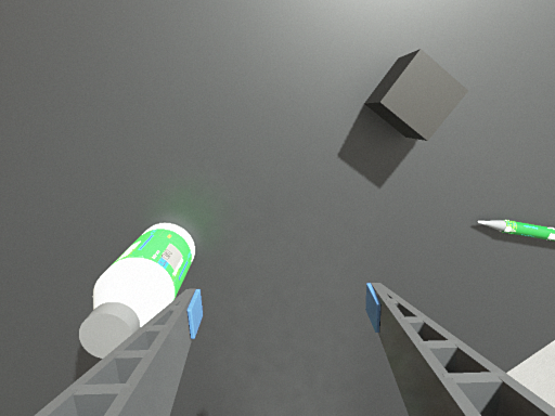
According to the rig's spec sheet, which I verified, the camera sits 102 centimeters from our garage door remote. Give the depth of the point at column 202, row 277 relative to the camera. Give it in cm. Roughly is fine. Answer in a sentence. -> That's 34 centimeters.
